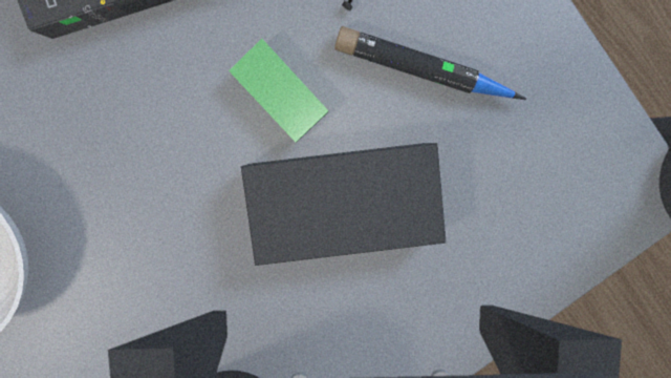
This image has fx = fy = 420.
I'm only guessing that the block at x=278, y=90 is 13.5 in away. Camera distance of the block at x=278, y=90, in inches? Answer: Somewhere near 10.7 in.
